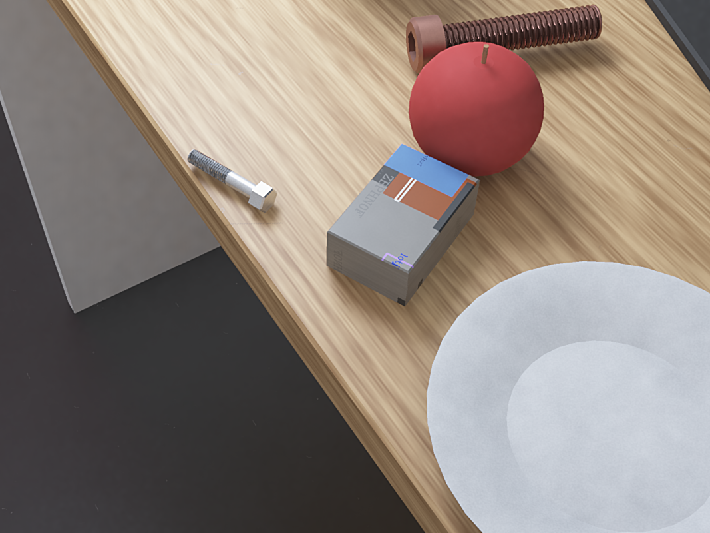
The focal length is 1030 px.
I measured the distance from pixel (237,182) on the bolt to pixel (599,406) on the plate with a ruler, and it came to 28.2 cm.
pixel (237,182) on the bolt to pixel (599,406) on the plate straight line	28.2 cm
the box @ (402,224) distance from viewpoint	65.5 cm
